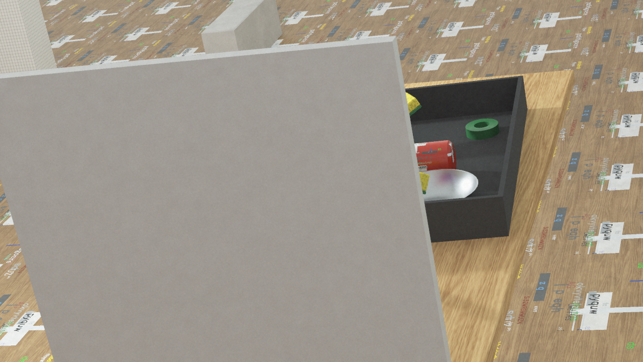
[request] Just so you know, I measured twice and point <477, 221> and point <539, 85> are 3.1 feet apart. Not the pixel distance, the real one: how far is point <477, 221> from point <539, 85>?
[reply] 3.1 feet
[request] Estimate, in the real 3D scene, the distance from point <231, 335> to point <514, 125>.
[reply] Approx. 4.2 feet
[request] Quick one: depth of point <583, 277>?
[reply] Approx. 15 feet
